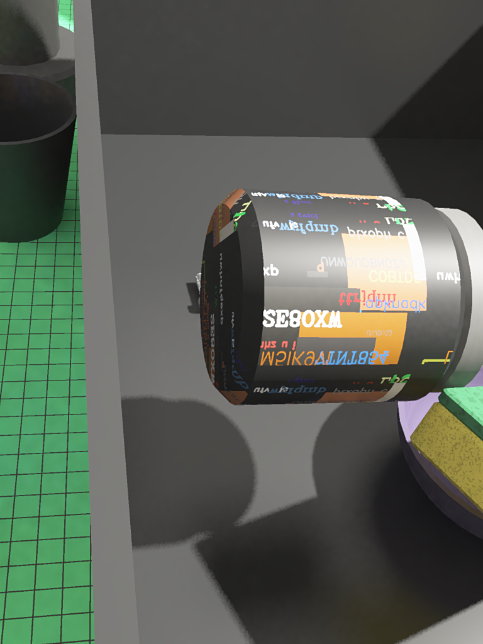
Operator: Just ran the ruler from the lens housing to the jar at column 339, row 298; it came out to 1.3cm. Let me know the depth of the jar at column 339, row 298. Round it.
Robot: Roughly 26cm. The 1.3cm figure must have the wrong number or unit.
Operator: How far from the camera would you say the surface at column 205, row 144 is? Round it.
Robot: About 60cm
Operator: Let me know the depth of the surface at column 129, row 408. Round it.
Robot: About 40cm
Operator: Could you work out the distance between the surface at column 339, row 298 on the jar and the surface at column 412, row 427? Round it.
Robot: About 16cm
